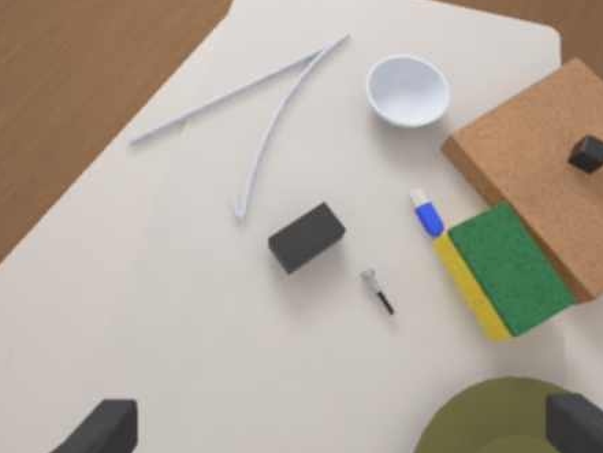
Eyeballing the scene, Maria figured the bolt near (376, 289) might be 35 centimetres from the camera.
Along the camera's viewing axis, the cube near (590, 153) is 37 centimetres out.
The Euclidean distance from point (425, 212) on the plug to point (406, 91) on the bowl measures 13 centimetres.
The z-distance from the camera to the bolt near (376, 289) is 37 centimetres.
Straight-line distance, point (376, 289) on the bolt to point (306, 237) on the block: 7 centimetres.
